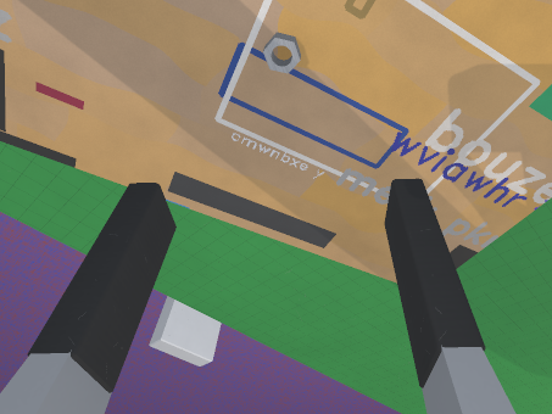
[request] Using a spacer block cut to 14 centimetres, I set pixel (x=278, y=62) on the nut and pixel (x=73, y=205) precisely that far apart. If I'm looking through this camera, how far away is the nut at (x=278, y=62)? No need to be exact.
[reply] The camera is 13 centimetres from the nut at (x=278, y=62).
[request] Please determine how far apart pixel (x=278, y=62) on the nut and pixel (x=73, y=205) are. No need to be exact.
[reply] It comes to 14 centimetres.
